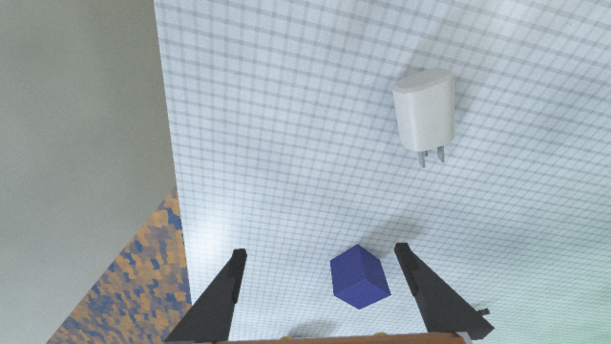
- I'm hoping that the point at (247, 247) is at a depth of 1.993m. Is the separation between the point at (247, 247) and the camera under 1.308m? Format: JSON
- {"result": true}
